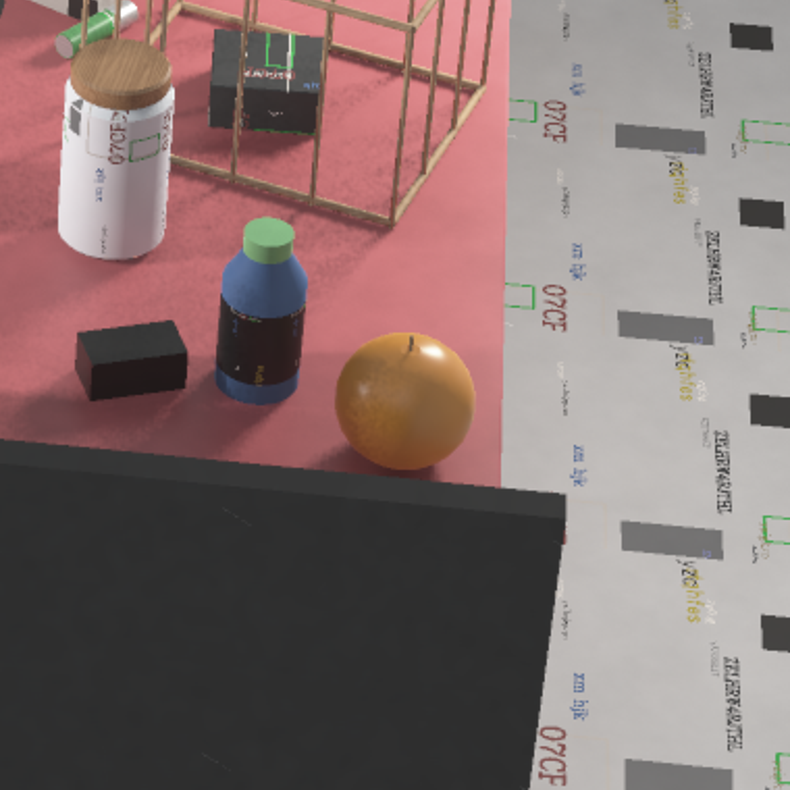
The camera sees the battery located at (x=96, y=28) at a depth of 3.18 m.
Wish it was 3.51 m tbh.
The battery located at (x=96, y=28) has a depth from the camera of 3.18 m.
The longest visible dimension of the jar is 0.14 m.
